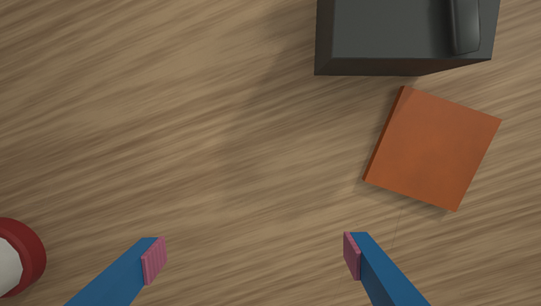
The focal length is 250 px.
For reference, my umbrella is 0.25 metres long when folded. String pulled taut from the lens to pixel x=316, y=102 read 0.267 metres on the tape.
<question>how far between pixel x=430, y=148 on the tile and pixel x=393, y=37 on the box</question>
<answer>0.144 metres</answer>
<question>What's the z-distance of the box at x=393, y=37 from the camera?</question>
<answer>0.17 metres</answer>
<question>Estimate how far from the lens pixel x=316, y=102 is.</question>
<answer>0.267 metres</answer>
